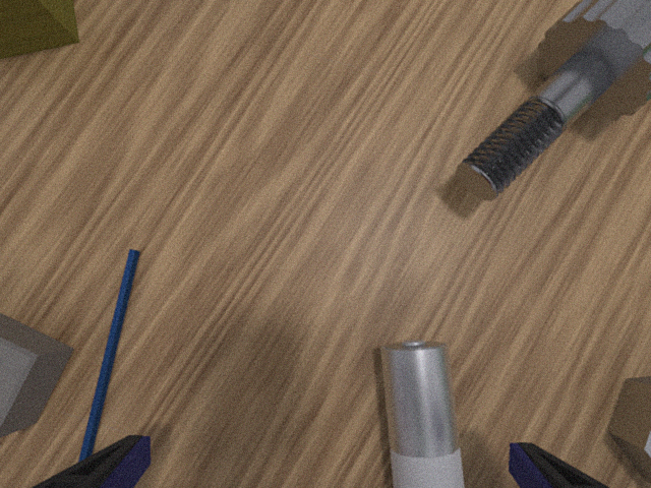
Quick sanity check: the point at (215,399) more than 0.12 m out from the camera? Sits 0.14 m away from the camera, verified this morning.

Yes.

